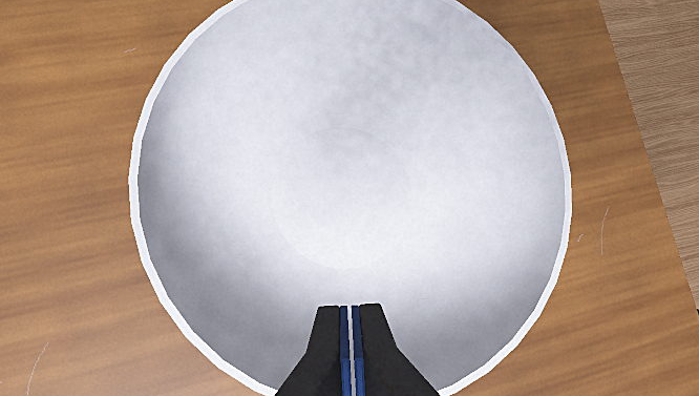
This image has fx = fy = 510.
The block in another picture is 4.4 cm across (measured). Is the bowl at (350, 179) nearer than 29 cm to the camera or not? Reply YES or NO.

YES

